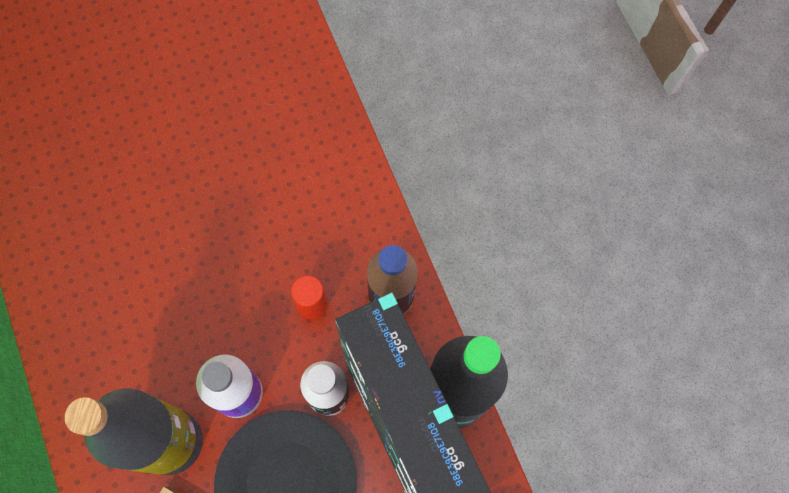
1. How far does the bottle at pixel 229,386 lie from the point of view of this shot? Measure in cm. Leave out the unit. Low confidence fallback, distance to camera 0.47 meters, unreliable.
88.2
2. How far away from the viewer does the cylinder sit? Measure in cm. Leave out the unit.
96
